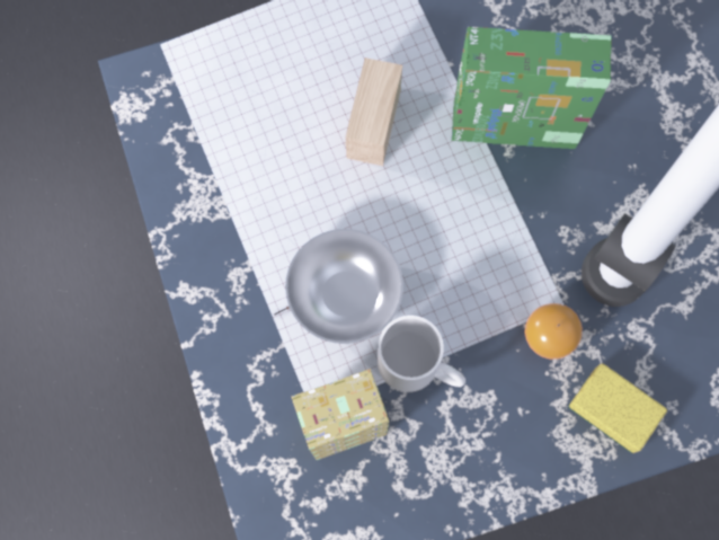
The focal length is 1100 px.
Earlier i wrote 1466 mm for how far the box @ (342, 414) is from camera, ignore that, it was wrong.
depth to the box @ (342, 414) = 1199 mm
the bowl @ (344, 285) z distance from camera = 1396 mm
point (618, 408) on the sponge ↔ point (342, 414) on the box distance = 352 mm
